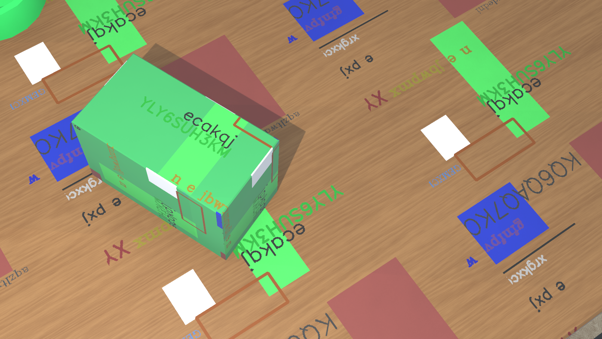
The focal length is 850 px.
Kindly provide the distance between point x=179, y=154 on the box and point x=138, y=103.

approximately 0.05 m

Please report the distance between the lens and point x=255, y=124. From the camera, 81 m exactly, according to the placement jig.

I think there's been a mix-up: it looks like 0.64 m, not 81 m.

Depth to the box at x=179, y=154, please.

approximately 0.54 m

